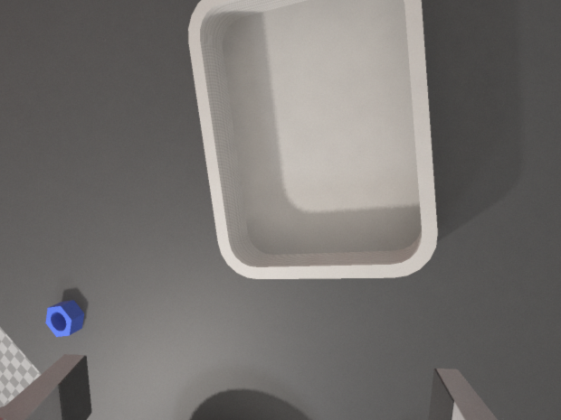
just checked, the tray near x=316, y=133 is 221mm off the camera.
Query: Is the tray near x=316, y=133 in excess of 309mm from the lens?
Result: Nope
